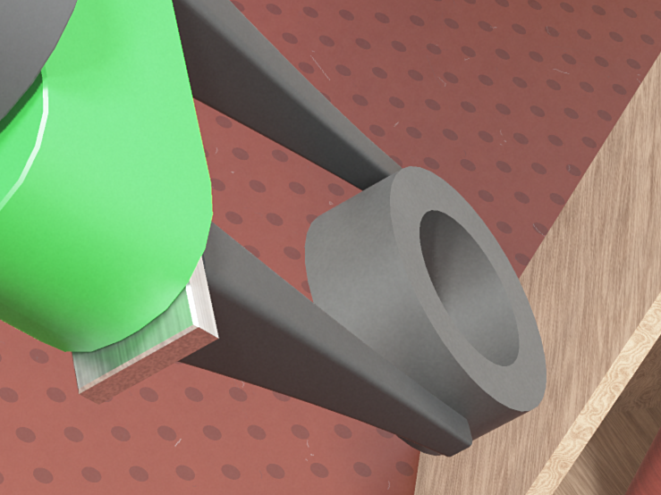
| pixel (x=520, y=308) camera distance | 57.5 cm |
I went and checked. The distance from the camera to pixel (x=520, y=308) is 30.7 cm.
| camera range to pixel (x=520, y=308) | 30.7 cm |
